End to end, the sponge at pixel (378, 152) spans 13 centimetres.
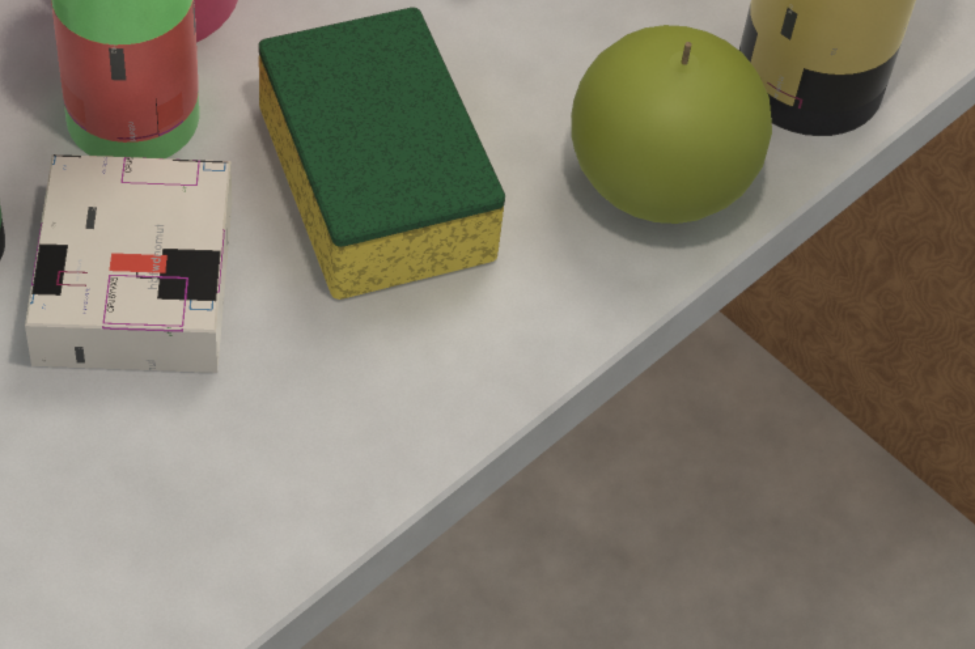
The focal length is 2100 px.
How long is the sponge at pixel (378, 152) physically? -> 13 centimetres.
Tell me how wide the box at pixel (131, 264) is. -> Approx. 8.2 centimetres.
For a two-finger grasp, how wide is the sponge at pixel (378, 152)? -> Approx. 8.6 centimetres.
